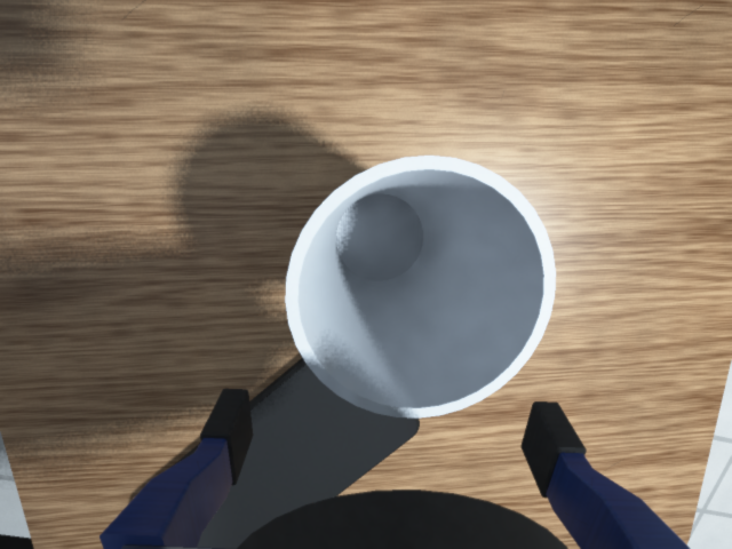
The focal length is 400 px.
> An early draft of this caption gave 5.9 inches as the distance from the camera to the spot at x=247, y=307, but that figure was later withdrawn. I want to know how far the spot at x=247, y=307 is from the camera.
7.6 inches.
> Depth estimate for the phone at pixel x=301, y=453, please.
8.2 inches.
